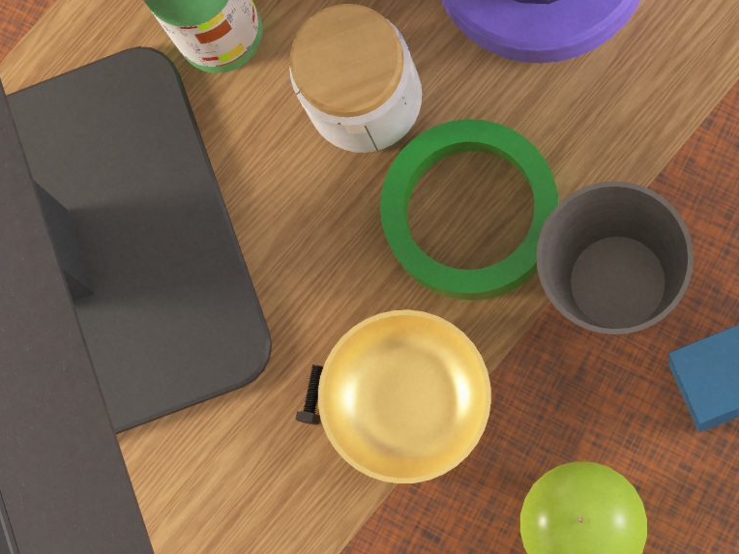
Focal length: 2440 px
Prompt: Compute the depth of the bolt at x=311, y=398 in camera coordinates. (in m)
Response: The depth is 1.42 m.

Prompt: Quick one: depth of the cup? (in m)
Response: It's roughly 1.42 m from the lens.

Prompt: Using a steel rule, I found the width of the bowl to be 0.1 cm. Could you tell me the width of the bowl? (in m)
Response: Roughly 0.1 m. The 0.1 cm figure must have the wrong number or unit.

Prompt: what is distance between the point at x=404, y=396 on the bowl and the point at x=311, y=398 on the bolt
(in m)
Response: Straight line: 0.05 m.

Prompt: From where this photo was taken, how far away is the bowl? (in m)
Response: Roughly 1.42 m.

